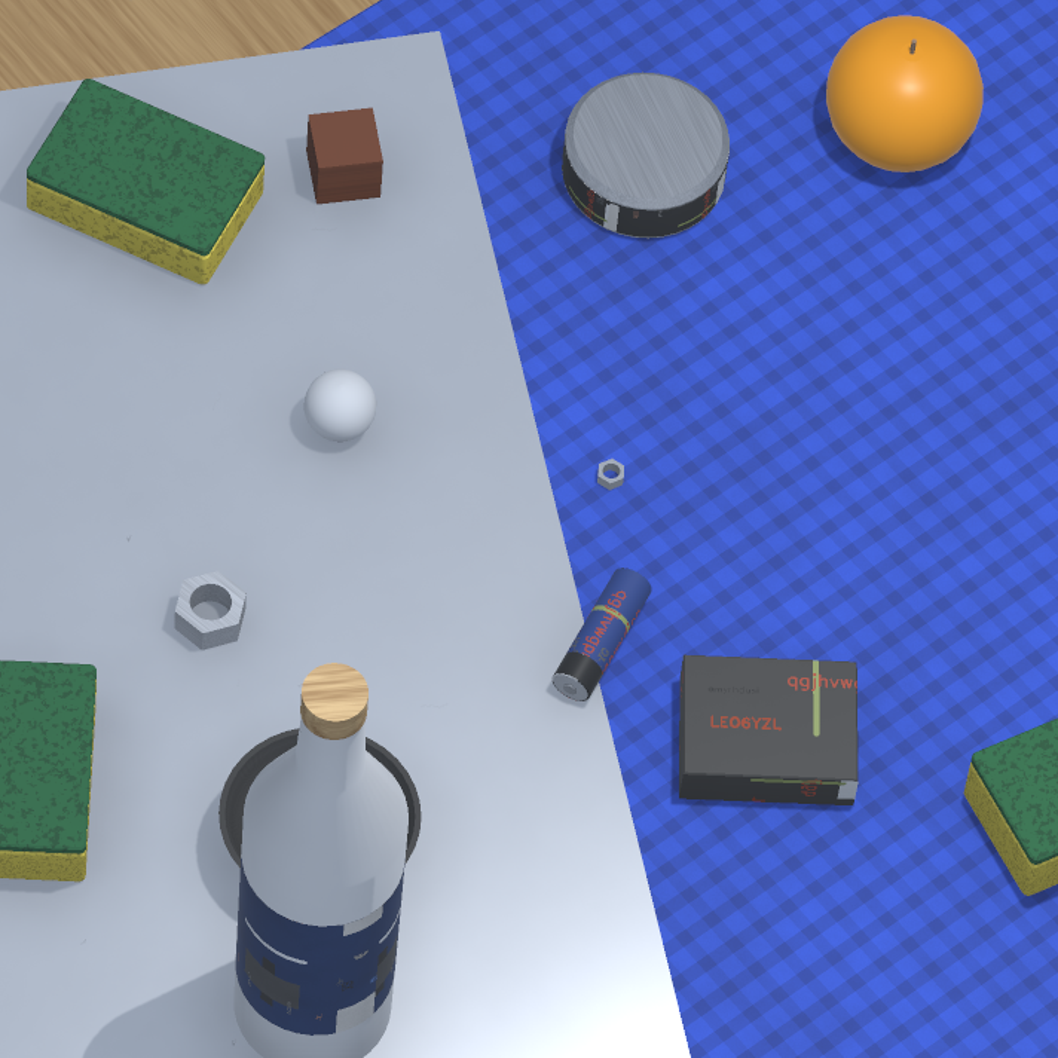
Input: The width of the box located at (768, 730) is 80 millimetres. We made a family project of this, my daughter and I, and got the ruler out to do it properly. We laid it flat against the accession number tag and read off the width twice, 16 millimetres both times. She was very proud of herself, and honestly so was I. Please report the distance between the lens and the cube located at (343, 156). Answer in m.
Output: 3.41 m.
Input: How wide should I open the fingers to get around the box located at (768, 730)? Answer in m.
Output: 0.08 m.
